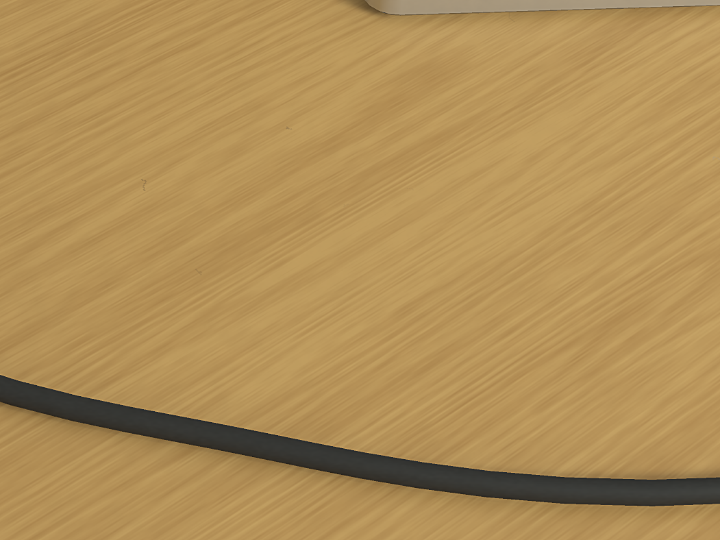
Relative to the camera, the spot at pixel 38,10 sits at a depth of 396 mm.
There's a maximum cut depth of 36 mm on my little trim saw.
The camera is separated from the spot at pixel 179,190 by 360 mm.
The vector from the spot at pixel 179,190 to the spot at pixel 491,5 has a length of 90 mm.
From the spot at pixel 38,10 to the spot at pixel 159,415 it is 123 mm.
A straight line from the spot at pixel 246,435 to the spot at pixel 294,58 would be 108 mm long.
